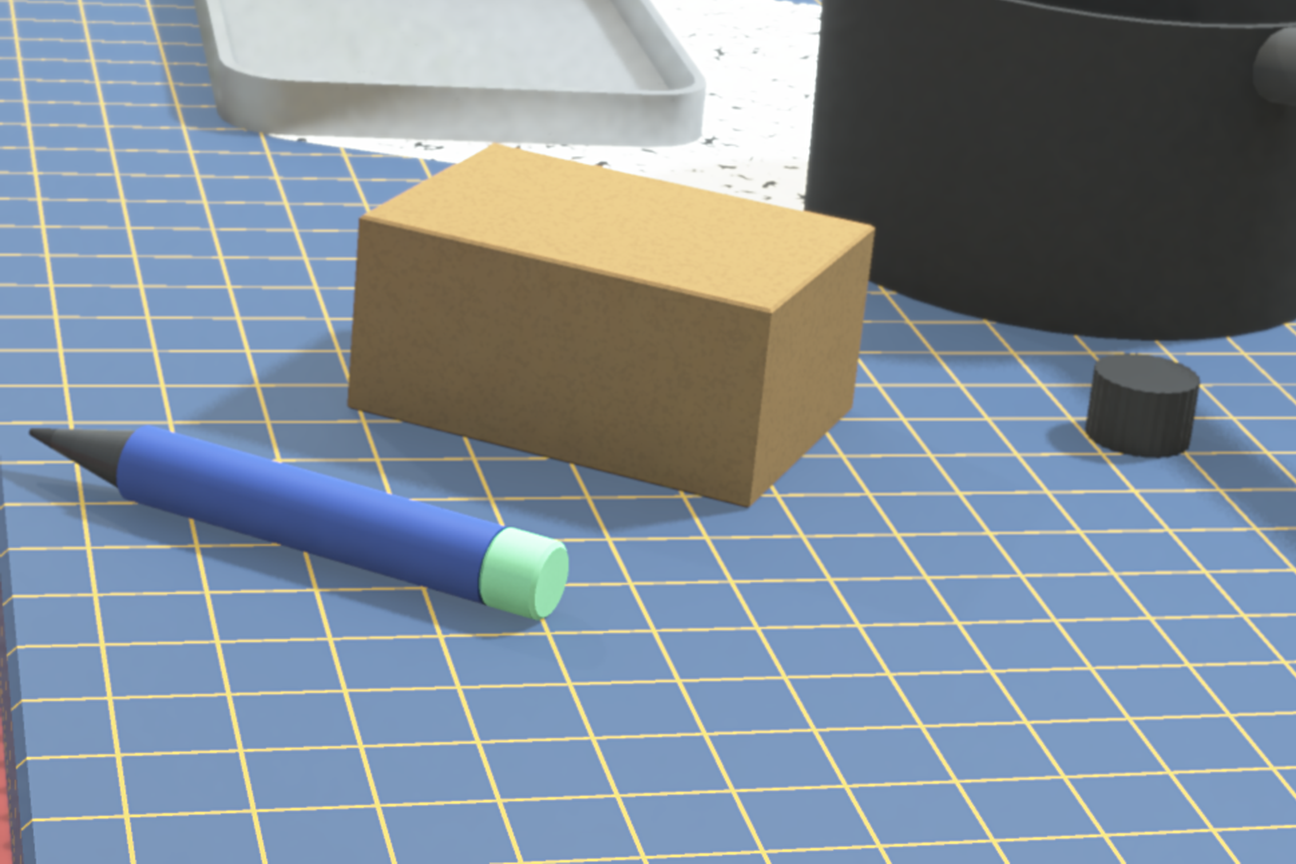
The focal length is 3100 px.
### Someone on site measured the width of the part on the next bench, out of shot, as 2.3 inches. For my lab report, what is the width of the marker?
0.7 inches

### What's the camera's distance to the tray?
43.2 inches

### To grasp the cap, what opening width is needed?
1.1 inches

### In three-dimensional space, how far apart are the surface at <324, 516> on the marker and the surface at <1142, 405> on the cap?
9 inches

